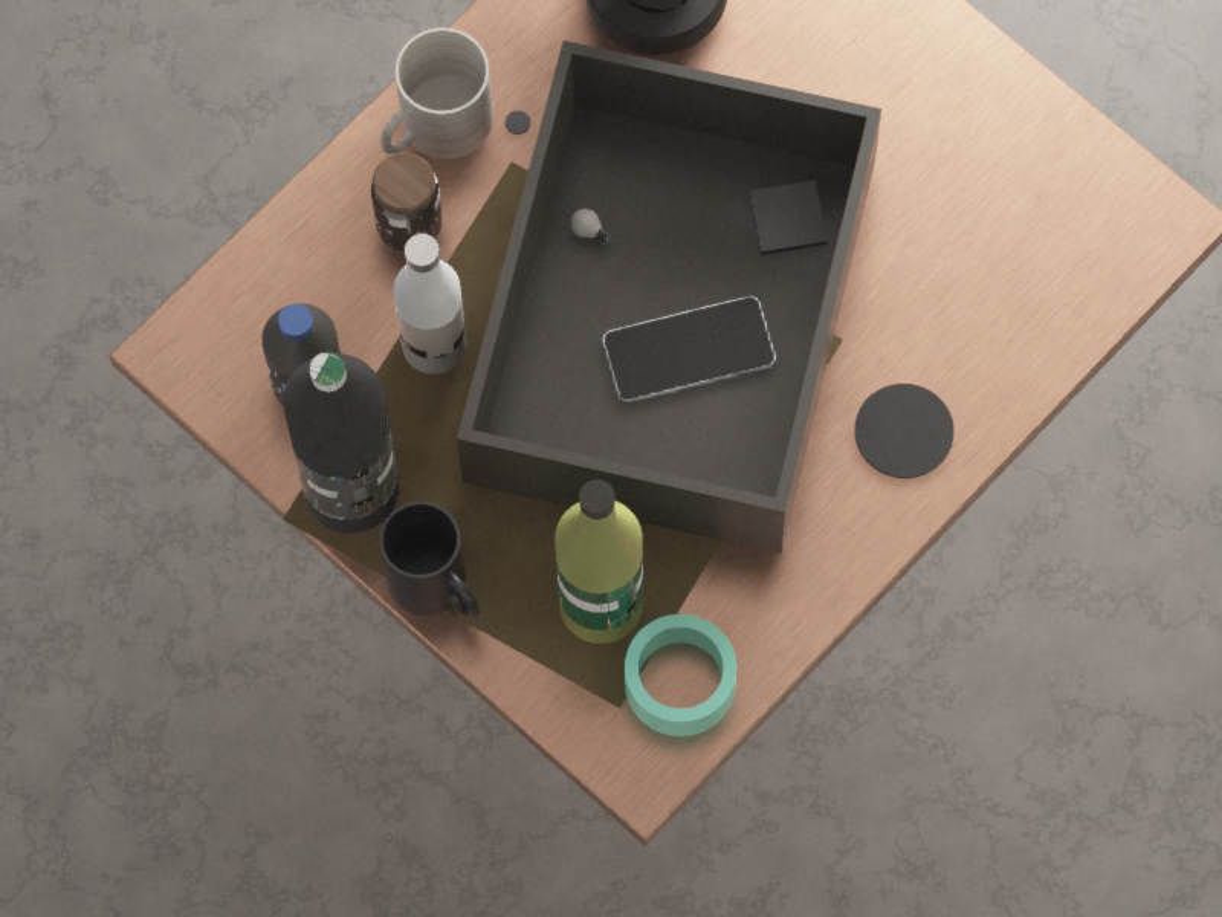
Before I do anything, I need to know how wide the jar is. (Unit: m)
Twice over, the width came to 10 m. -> That 10 m doesn't fit this picture. I'd estimate 0.06 m.
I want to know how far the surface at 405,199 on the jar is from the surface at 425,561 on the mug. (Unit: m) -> 0.33 m
